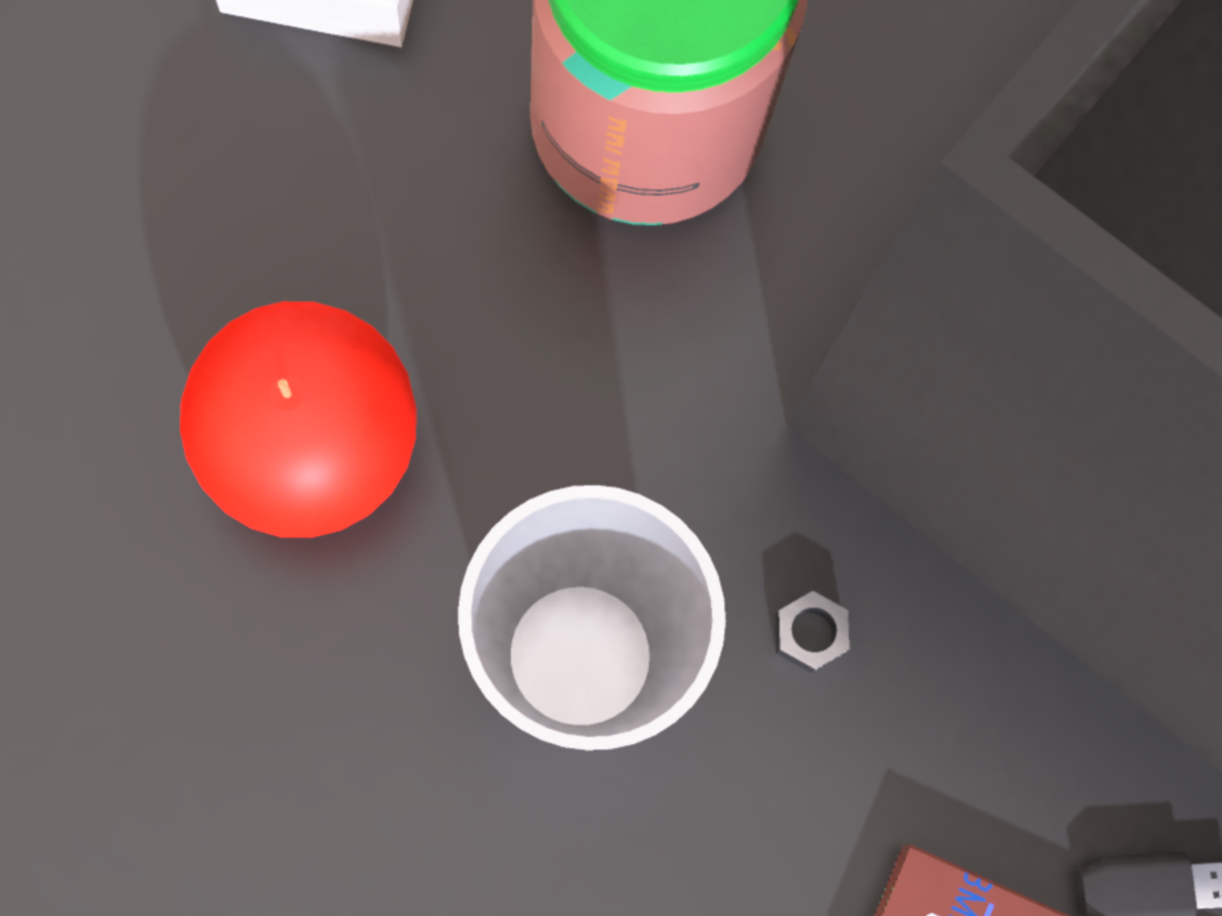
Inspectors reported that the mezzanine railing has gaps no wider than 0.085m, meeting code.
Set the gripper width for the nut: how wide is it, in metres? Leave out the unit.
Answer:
0.023
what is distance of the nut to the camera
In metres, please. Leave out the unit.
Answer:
0.577
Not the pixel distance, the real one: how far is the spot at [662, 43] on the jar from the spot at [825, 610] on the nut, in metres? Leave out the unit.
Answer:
0.172
